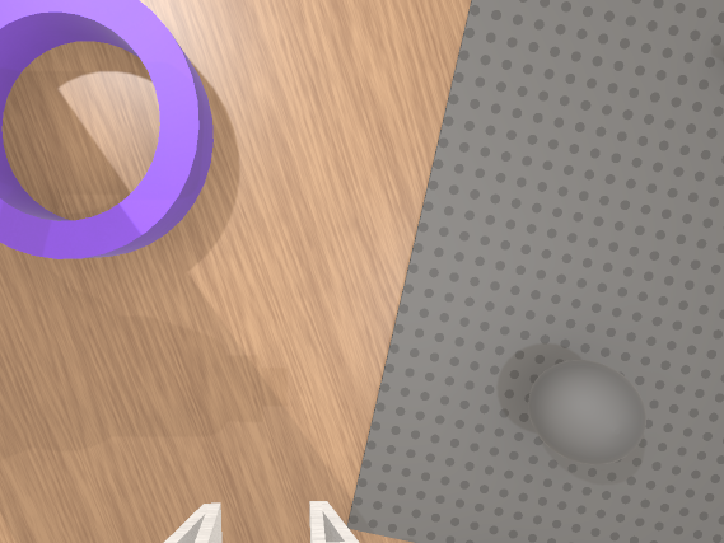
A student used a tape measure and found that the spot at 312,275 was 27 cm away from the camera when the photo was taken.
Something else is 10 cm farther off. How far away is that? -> 37 cm
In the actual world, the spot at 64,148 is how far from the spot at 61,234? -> 6.3 cm
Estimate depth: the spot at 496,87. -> 27.2 cm
